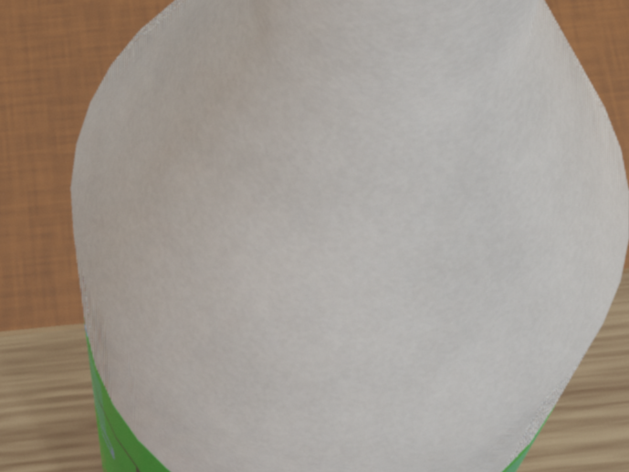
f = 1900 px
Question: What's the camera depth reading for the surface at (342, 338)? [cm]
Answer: ~23 cm

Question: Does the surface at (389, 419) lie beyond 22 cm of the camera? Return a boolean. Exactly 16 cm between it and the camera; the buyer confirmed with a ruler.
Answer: false

